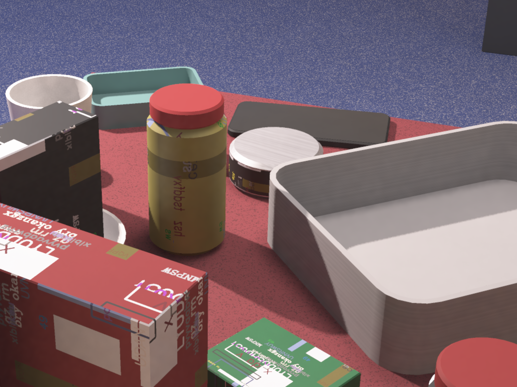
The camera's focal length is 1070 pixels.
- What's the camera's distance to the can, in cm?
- 95.6 centimetres
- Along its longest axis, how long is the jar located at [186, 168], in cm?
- 13.8 centimetres
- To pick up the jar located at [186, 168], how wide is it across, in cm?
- 6.2 centimetres
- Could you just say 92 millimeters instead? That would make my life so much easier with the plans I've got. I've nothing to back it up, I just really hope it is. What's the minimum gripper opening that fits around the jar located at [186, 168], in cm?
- 6.2 centimetres
